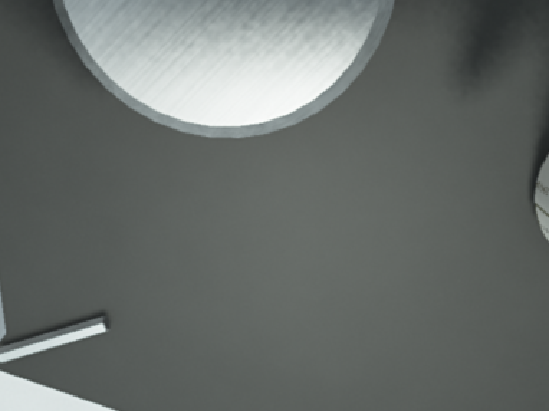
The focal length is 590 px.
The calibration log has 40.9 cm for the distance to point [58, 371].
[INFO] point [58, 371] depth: 40.9 cm
